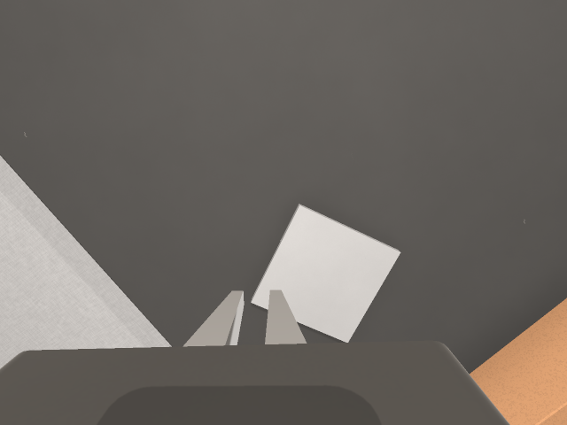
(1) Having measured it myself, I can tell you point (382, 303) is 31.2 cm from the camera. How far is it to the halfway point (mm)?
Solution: 156 mm
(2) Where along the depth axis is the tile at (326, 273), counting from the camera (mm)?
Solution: 296 mm
